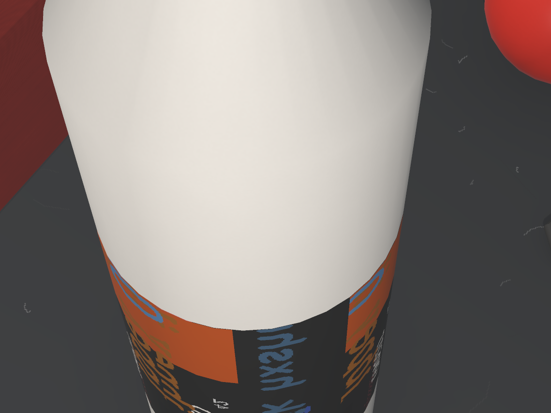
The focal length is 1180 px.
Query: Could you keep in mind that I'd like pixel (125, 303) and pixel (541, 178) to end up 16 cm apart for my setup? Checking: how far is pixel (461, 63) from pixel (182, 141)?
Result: 32.8 cm.
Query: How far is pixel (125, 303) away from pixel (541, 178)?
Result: 24 cm.
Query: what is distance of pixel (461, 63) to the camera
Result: 54.9 cm.
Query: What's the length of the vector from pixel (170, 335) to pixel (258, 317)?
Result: 3.5 cm.
